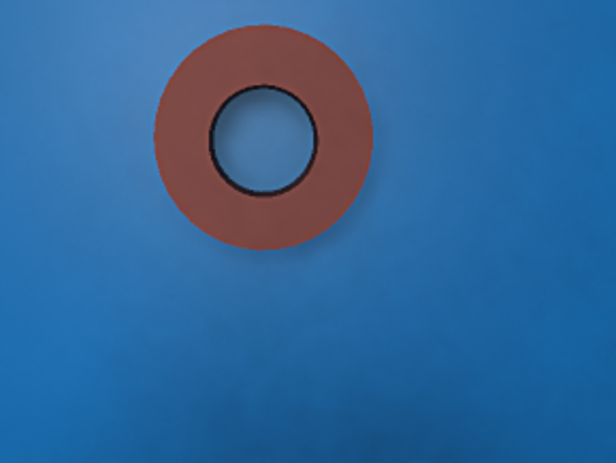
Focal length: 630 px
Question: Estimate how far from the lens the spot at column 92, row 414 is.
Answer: about 21.5 centimetres

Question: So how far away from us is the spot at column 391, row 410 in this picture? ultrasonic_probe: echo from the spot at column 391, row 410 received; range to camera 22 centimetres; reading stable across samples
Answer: 22 centimetres

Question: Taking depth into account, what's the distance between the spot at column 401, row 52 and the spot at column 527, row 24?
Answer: about 3.9 centimetres

